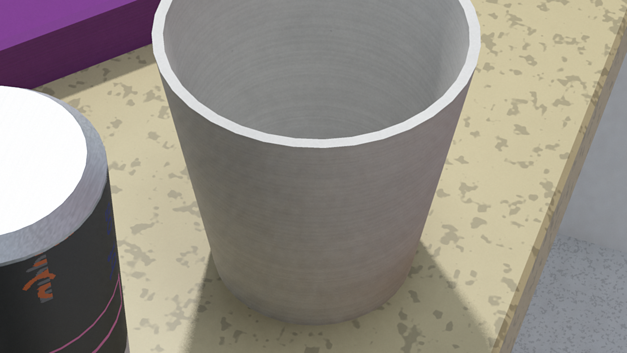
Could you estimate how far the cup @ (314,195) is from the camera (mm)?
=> 432 mm
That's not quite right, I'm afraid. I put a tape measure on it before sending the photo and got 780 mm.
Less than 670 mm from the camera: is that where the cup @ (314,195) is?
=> no
